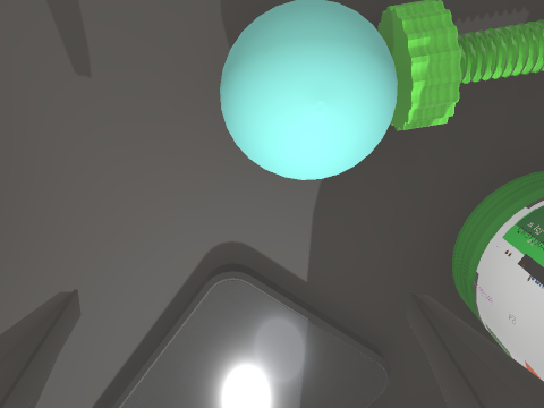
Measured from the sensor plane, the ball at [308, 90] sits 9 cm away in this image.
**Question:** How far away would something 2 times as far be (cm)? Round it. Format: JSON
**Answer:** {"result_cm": 18}

